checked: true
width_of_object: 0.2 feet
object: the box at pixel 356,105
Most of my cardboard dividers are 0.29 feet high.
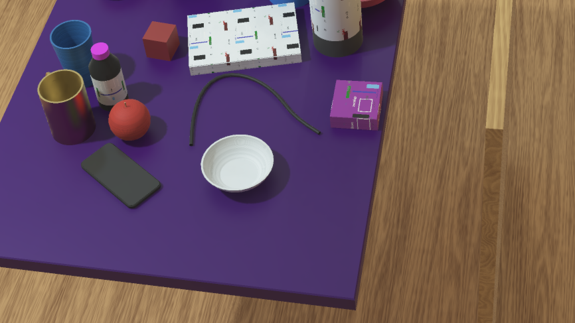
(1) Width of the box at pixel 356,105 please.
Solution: 0.2 feet
